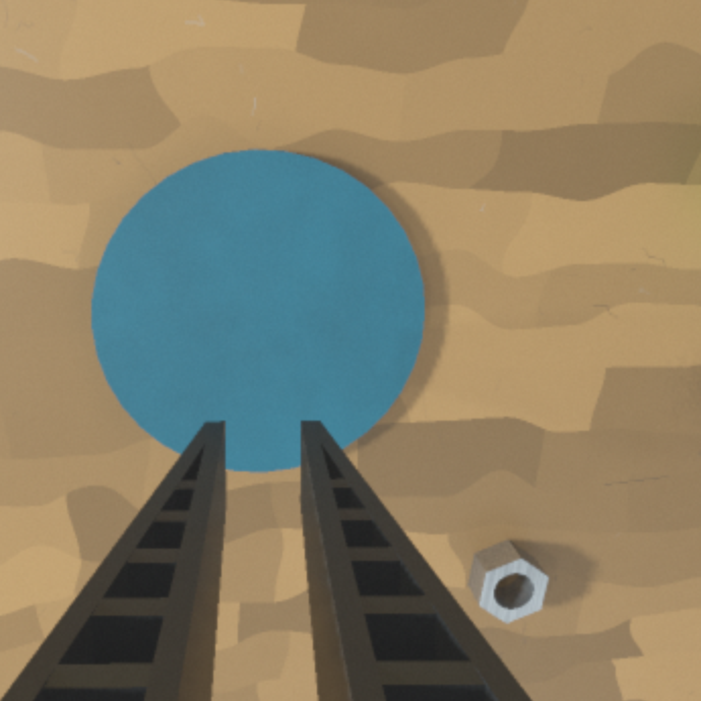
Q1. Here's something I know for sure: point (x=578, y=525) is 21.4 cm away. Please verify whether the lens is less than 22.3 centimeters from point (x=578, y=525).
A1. yes

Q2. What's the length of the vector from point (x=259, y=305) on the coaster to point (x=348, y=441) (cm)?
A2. 4.4

